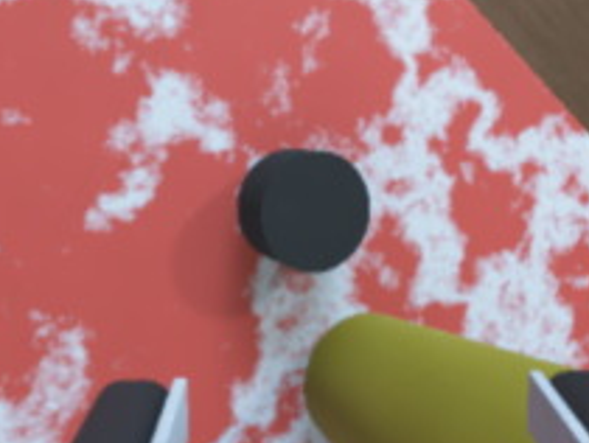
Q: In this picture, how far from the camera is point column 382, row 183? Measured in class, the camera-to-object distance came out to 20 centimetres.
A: 20 centimetres.
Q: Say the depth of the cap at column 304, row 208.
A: 16.9 centimetres.
